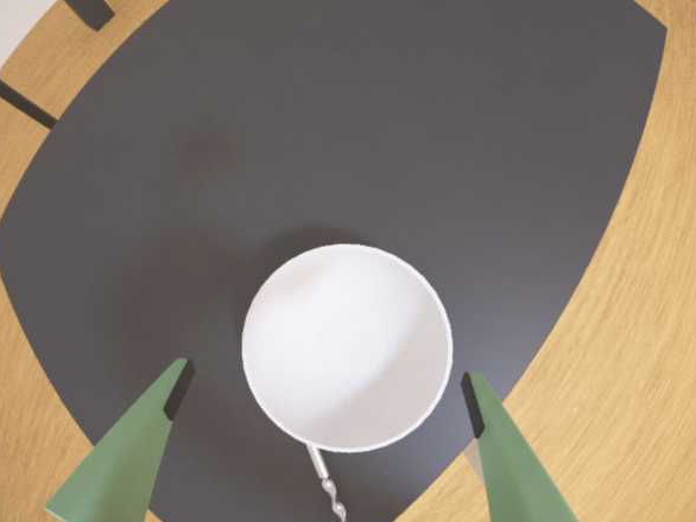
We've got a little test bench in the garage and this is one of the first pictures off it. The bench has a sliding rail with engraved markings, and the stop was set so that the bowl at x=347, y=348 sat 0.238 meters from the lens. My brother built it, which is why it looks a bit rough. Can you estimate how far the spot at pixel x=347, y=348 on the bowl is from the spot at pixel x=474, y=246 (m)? Straight line: 0.123 meters.
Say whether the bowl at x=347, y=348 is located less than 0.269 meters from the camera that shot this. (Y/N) Y.
